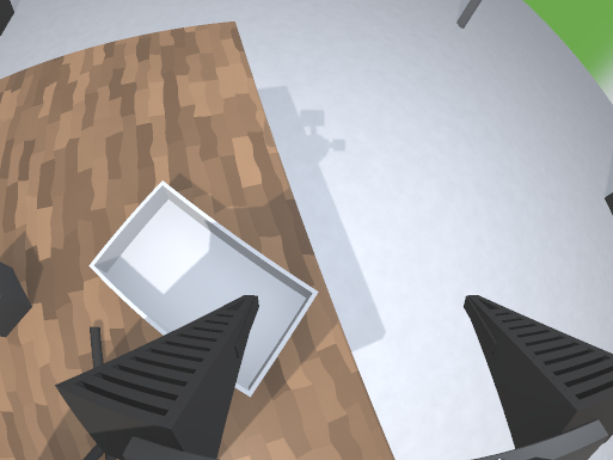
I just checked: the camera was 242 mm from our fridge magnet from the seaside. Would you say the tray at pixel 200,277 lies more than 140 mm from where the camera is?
yes

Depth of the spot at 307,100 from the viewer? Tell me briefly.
1208 mm.

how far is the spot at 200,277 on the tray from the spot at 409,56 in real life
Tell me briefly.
Around 1746 mm.

